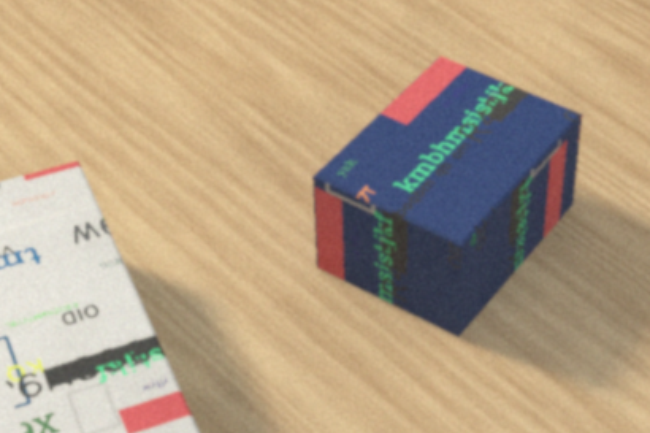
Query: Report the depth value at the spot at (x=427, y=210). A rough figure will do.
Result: 44 cm.
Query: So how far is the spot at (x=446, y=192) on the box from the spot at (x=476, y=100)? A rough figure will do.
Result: 4 cm.
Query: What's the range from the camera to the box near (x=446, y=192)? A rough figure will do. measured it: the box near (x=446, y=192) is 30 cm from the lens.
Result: 30 cm.
